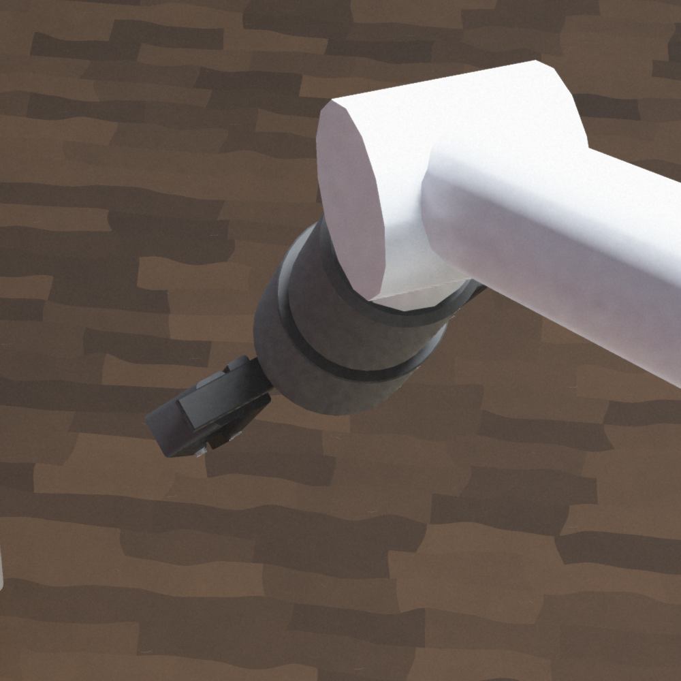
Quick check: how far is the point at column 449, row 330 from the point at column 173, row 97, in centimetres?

Approx. 47.2 cm.

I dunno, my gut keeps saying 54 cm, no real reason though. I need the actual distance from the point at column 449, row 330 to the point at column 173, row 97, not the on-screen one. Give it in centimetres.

Approx. 47.2 cm.

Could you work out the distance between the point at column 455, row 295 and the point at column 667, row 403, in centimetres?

Approx. 167.5 cm.

